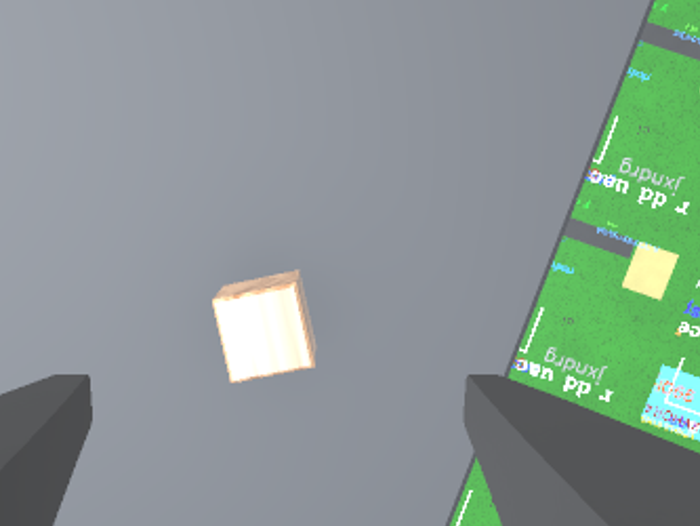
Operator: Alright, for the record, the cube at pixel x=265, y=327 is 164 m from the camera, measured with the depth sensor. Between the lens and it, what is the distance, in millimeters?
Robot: About 164 mm, going by the photo. Is 164 m a typo?
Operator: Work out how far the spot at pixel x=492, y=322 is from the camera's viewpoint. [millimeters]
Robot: Approx. 189 mm
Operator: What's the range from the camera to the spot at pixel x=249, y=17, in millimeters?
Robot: Approx. 174 mm
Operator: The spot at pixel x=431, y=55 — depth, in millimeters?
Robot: Approx. 177 mm
